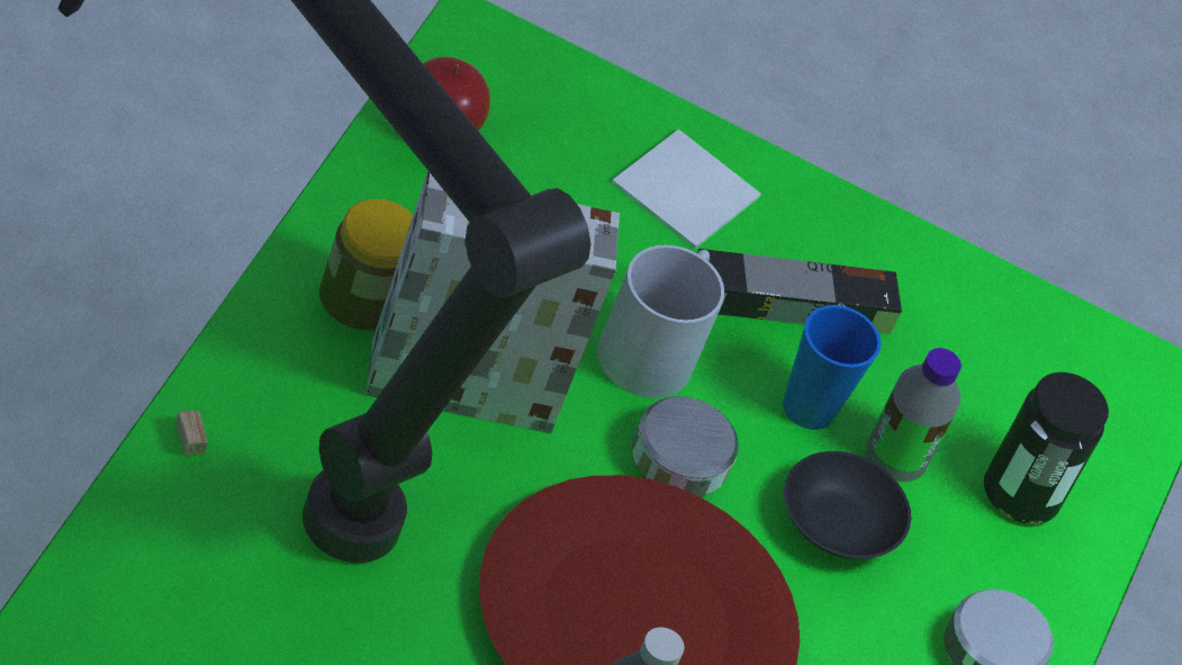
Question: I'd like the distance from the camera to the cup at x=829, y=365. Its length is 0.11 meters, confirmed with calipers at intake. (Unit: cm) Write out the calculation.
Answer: Real size = 11.0 cm, as given
Edge pixels: (814, 429), (850, 308)
Apparent size = sqrt((850 - 814)**2 + (429 - 308)**2) = 126 px
Focal length ~ 3820 px
Distance from the camera = focal length * real size / apparent size = 3820 * 11.0 / 126 = 333.5 cm
